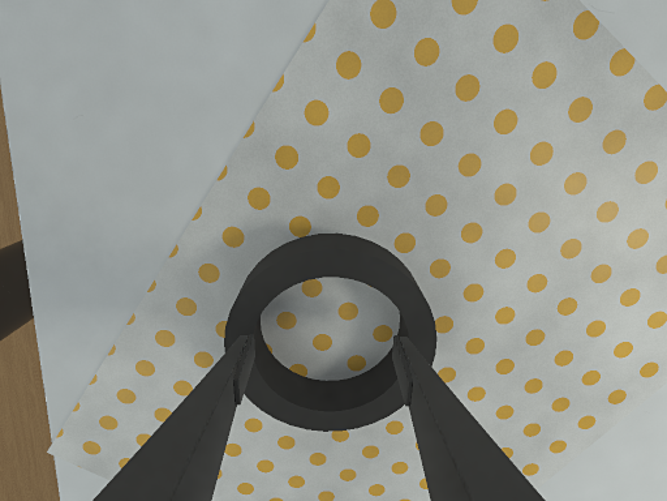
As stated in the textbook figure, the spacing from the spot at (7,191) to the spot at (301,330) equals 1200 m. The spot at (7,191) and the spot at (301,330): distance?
About 1214mm, going by the photo. Is 1200 m a typo?
